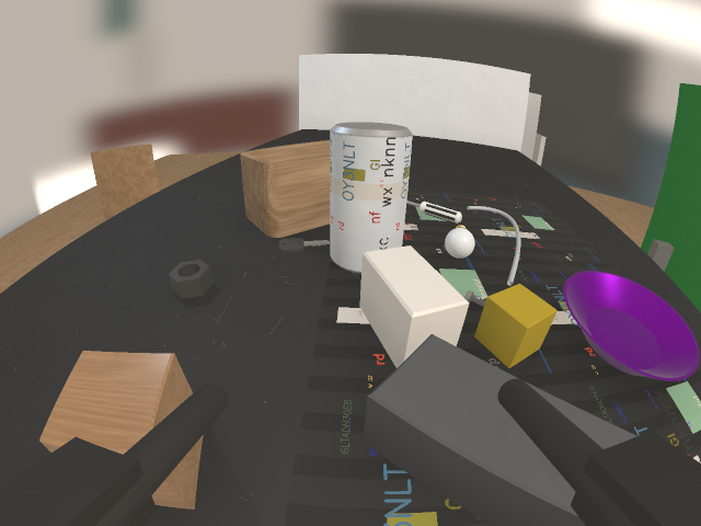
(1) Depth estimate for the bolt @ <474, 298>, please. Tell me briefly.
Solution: It's 24.3 centimetres away.
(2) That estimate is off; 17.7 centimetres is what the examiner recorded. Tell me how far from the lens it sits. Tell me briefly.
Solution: I'll go with the given 17.7 centimetres.
